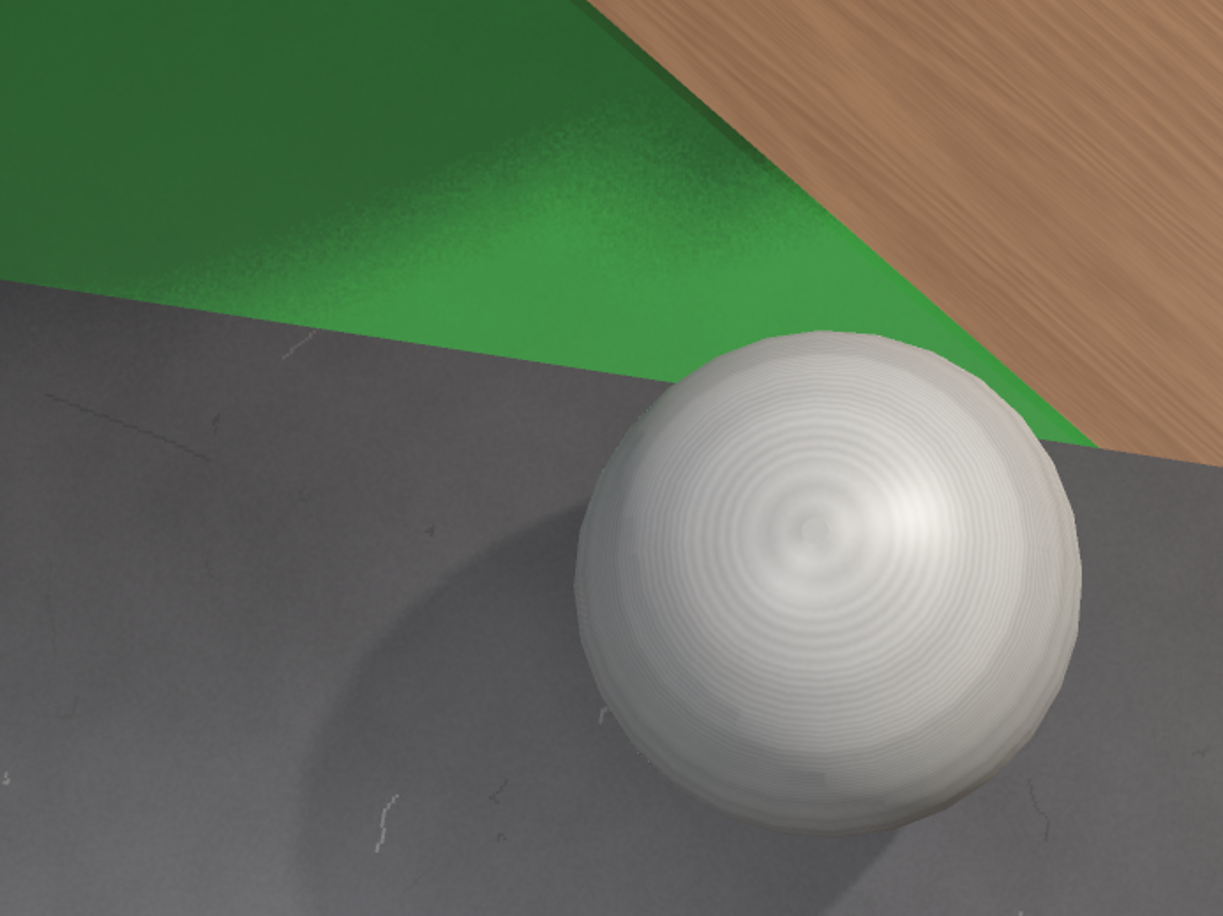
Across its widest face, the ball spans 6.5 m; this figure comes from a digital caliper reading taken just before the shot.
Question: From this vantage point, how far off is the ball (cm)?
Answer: 63.7 cm

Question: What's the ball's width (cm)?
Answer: That 6.5 m doesn't fit this picture. I'd estimate 6.5 cm.

